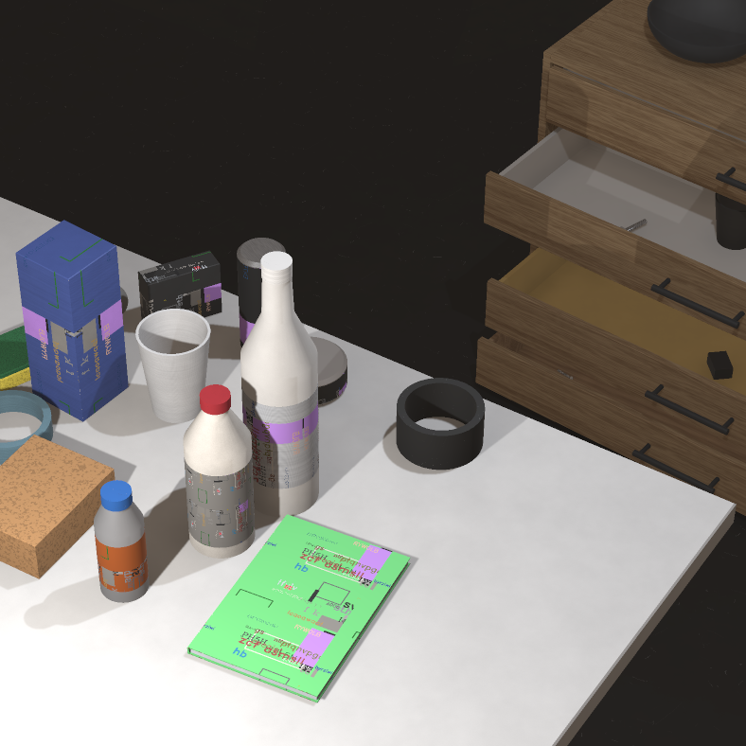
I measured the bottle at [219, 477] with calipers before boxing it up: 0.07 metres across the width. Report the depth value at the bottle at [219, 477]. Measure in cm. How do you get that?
Physical size = 7.0 cm (as stated)
Edge pixels: (184, 473), (252, 469)
Apparent size = sqrt((252 - 184)**2 + (473 - 469)**2) = 68 px
Focal length ~ 2190 px
Distance = focal length * physical size / apparent size = 2190 * 7.0 / 68 = 225.4 cm
